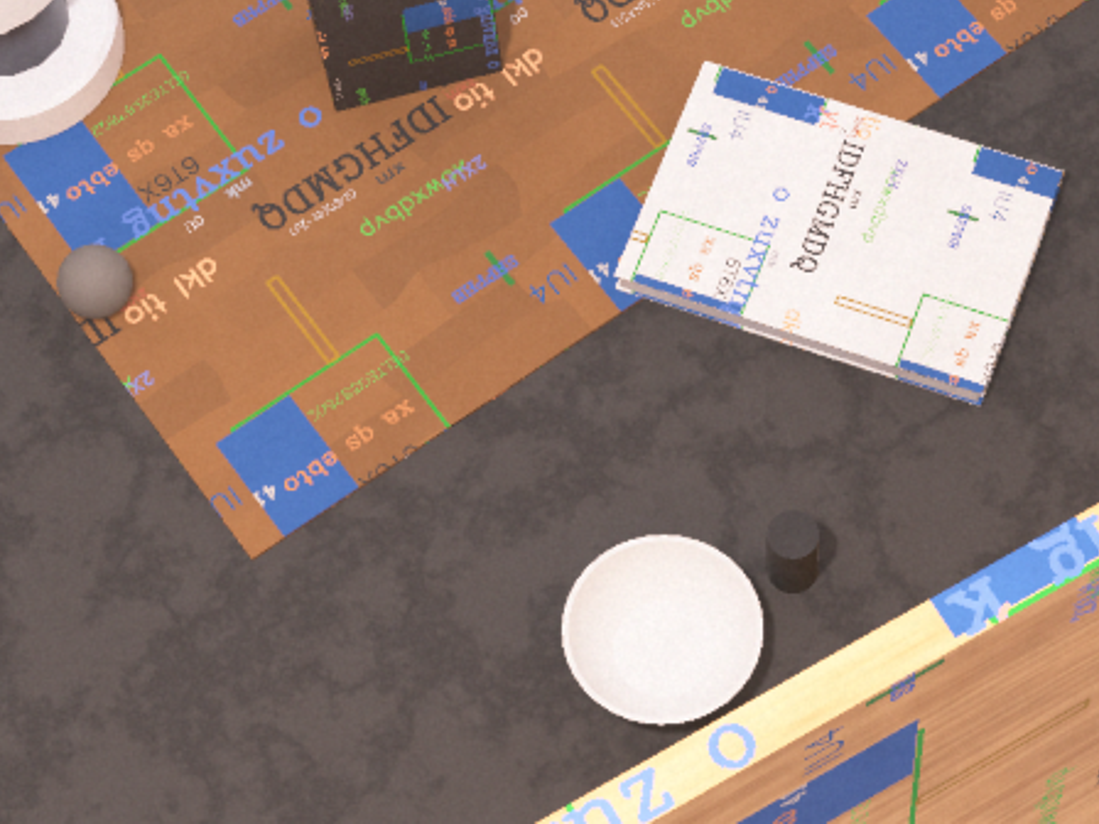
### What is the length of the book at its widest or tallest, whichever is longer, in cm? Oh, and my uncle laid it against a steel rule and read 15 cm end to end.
15 cm

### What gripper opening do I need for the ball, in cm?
3 cm

